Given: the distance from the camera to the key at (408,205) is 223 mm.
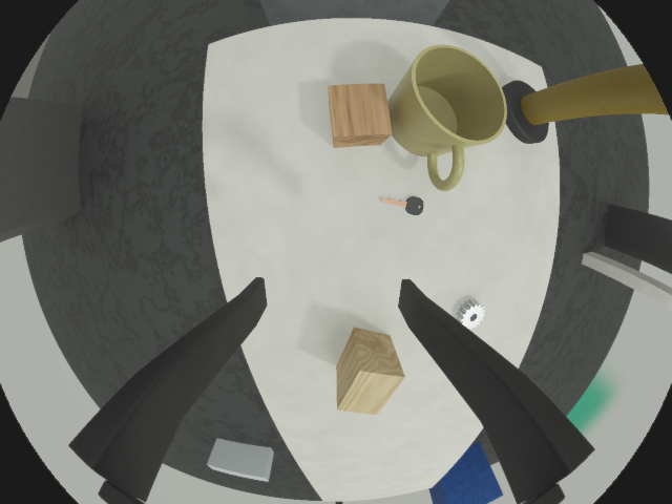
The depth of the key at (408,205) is 223 mm.
